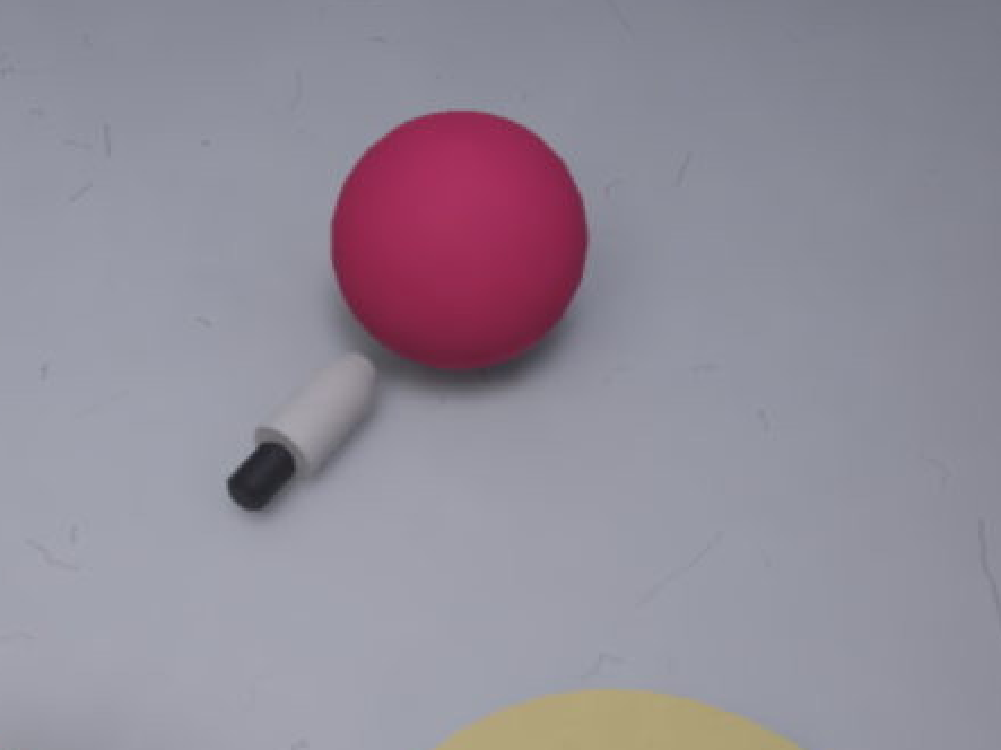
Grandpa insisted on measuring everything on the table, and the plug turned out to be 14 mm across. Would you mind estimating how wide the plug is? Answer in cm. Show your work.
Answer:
Actual size = 1.4 cm (your figure)
So the width is 1.4 cm.
